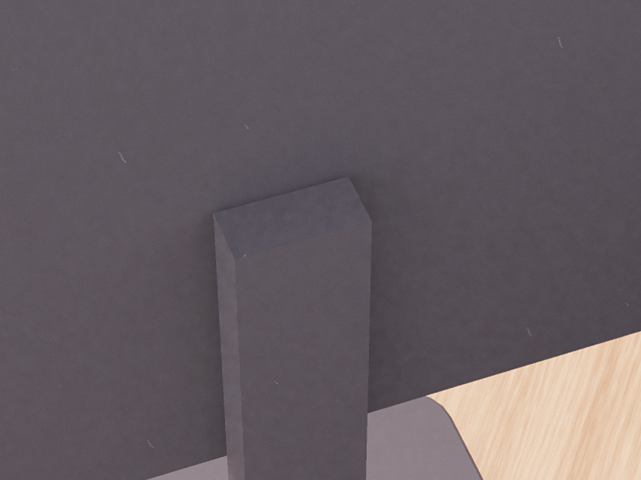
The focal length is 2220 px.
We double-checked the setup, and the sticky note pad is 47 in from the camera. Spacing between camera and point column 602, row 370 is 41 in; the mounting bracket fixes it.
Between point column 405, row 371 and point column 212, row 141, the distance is 7 in.
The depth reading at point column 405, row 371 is 34 in.
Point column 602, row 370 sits 41 in from the camera.
